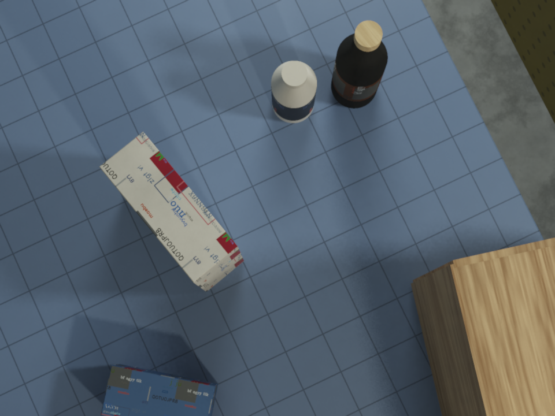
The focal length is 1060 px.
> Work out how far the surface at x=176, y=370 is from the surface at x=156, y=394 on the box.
76mm
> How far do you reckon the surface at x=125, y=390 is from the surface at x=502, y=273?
483mm
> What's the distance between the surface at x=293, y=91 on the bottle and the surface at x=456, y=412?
413mm
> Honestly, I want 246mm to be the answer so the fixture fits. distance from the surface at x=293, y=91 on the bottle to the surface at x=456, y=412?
413mm
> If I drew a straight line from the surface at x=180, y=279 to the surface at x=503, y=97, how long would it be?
986mm
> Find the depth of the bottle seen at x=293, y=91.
1245mm
